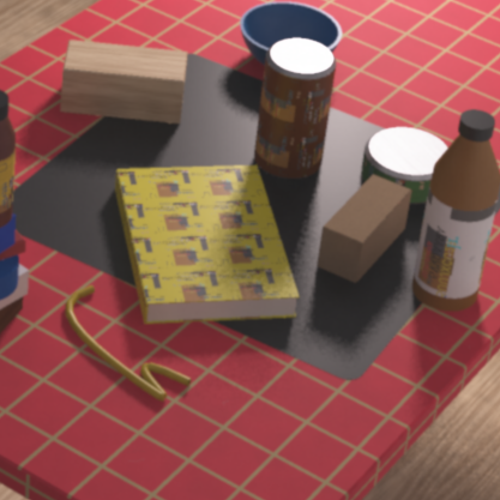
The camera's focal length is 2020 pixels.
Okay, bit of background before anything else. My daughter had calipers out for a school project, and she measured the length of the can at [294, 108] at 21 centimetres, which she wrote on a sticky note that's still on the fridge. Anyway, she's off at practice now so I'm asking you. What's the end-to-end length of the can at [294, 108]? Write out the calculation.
True size = 21.0 cm (from the question)
So the length is 21.0 cm.
